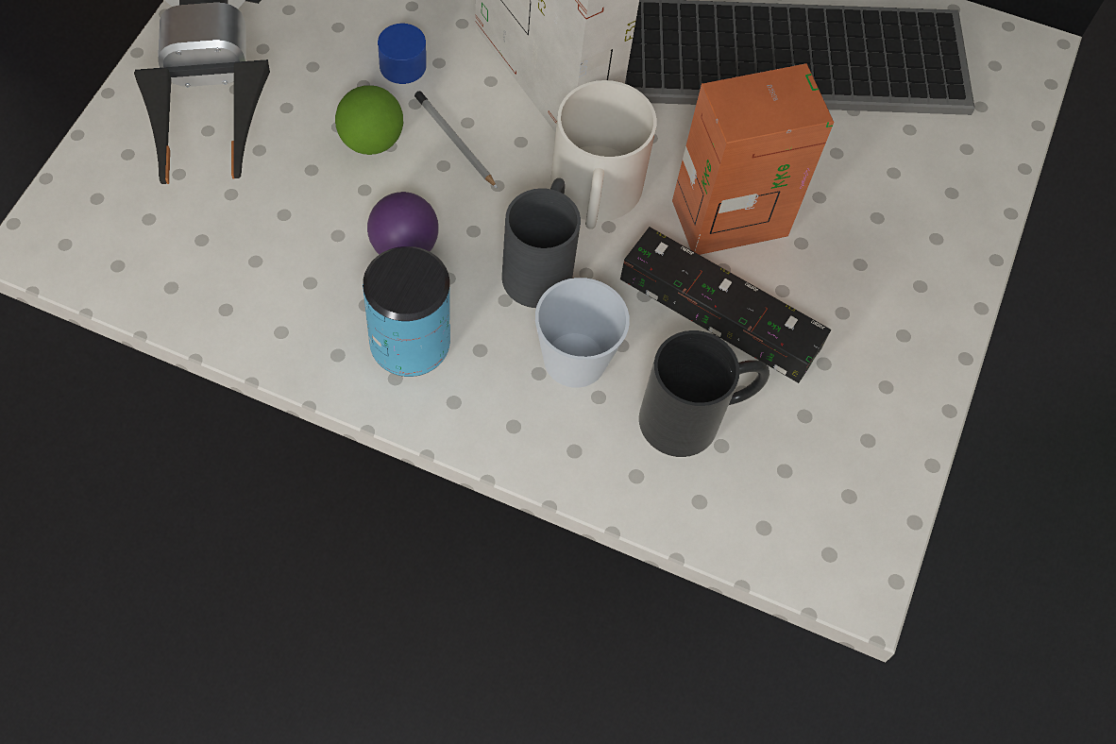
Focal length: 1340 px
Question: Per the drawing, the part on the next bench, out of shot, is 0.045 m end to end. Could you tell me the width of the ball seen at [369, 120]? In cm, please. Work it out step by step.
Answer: Depth ≈ 128.0 cm
Opposite edges: (335, 119), (402, 119)
Size in the image = 402 − 335 = 67 px
True size = depth × size in the image ÷ focal length = 128.0 × 67 ÷ 1340 = 6.4 cm
